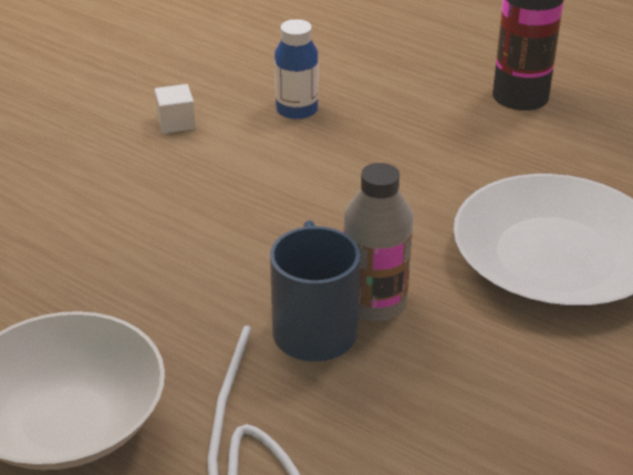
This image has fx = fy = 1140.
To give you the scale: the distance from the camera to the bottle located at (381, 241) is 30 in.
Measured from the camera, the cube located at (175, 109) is 38.7 in away.
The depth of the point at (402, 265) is 30.8 in.
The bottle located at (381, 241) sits 30 in from the camera.
